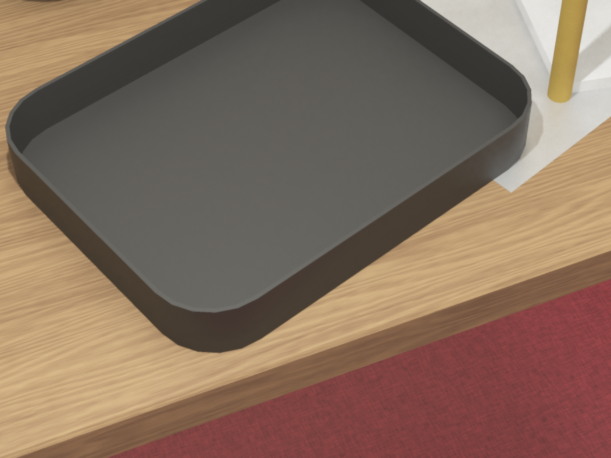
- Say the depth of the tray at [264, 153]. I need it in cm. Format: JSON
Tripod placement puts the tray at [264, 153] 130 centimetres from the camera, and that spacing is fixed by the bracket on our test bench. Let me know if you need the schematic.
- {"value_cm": 130}
